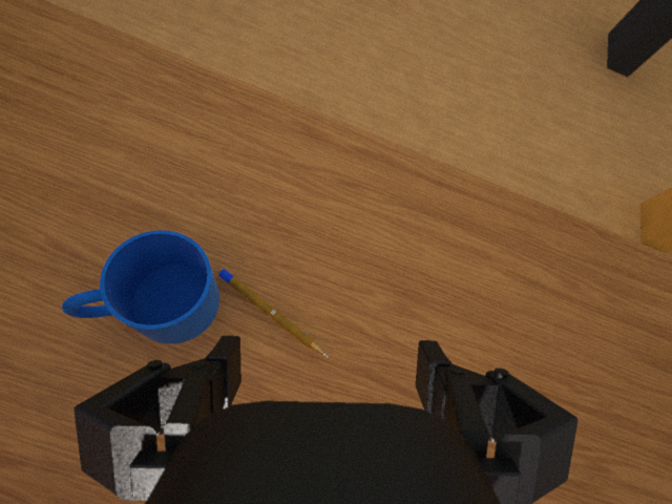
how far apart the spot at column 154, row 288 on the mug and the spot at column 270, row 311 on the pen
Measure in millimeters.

Straight line: 111 mm.

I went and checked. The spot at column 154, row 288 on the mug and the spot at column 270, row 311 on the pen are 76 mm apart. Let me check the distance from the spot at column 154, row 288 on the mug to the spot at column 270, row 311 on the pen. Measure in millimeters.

According to the information above, 76 mm.

